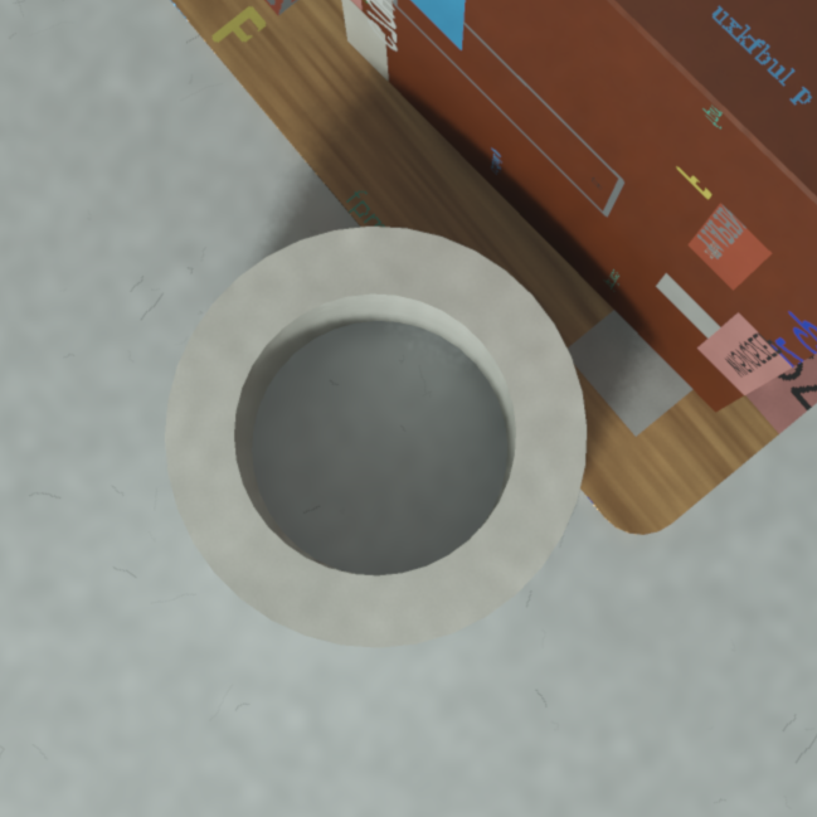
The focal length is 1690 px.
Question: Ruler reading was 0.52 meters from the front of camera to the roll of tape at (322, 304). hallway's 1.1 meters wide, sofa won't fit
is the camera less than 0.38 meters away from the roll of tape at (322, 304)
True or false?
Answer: false

